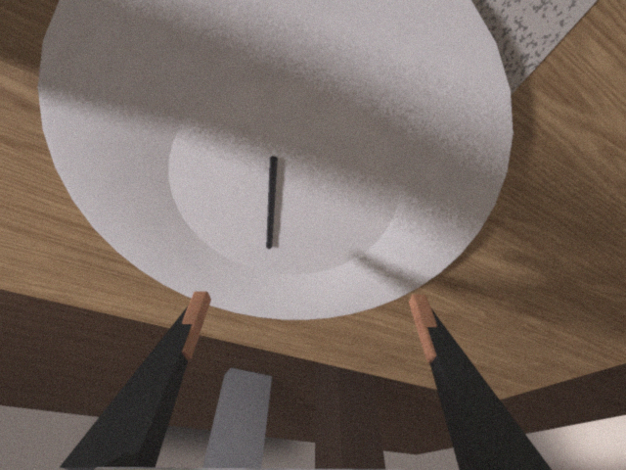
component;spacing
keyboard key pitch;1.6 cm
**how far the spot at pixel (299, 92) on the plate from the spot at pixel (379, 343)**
about 30.7 cm

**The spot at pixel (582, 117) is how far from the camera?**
about 14.8 cm

